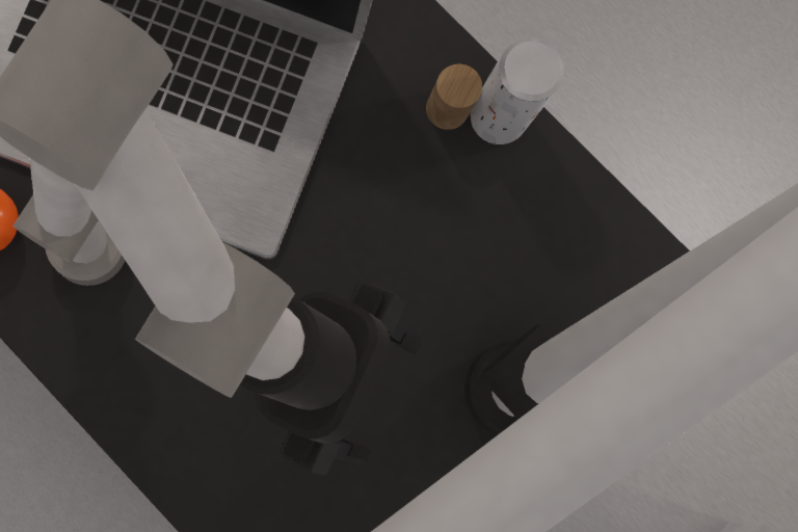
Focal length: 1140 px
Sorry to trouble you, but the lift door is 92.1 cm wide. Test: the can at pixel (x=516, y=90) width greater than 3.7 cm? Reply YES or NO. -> YES
